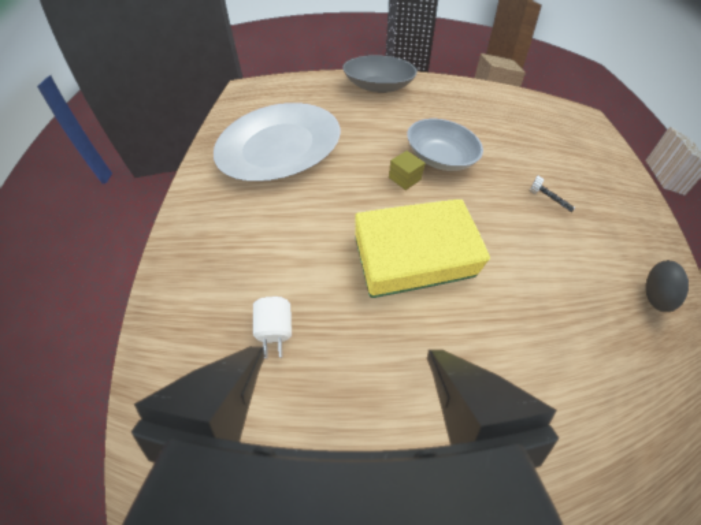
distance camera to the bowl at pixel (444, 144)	36.6 centimetres
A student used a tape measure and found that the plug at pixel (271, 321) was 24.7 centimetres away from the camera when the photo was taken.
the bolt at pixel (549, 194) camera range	34.3 centimetres
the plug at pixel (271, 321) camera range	24.7 centimetres
